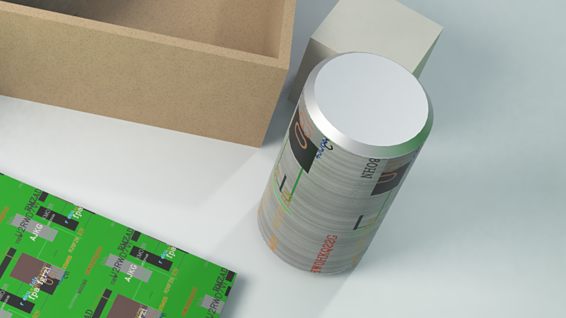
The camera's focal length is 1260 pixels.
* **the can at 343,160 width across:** 0.064m.
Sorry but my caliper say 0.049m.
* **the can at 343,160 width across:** 0.049m.
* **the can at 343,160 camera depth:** 0.471m.
